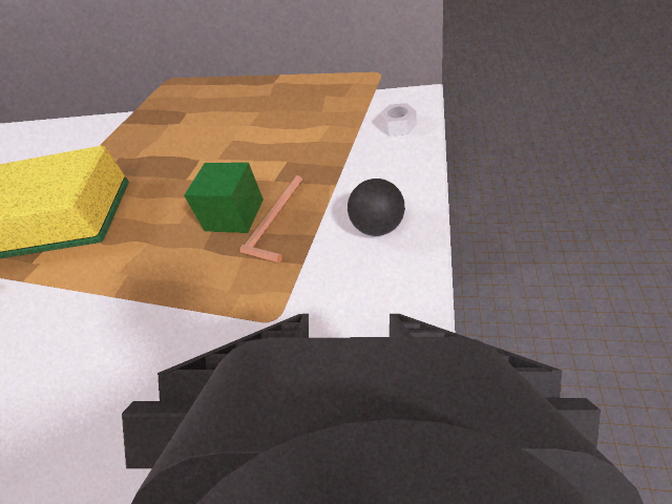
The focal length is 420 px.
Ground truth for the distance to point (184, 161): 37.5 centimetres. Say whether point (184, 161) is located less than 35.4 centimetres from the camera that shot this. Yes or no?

No

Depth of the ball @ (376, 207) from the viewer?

25.1 centimetres

